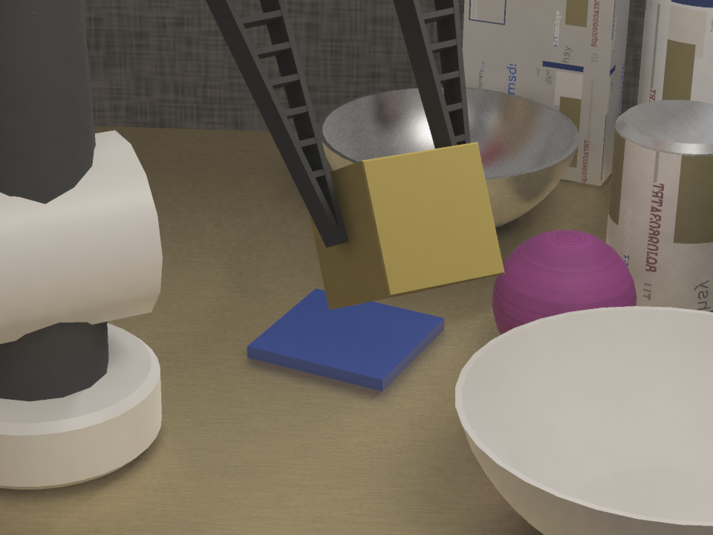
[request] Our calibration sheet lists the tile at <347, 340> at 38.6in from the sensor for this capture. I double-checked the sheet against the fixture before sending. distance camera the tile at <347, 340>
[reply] 38.6in
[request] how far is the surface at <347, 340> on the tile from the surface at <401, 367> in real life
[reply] approximately 1.4in
